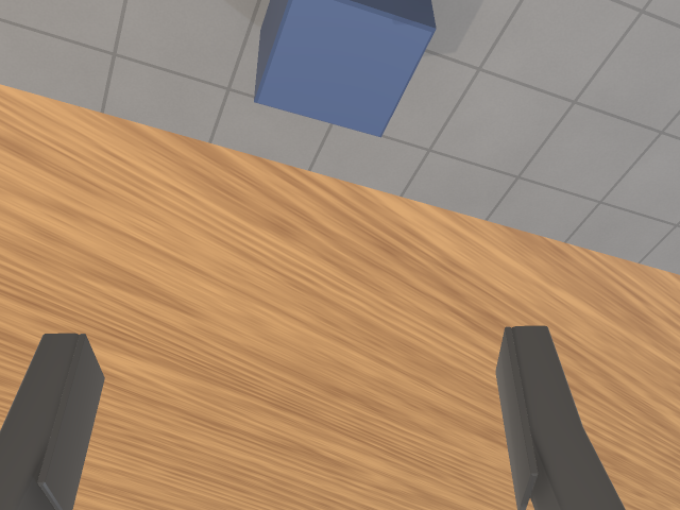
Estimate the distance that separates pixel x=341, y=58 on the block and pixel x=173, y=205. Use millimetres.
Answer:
approx 115 mm
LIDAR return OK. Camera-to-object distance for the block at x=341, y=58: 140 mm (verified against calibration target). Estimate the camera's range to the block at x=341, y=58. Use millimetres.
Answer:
The answer is 140 mm.
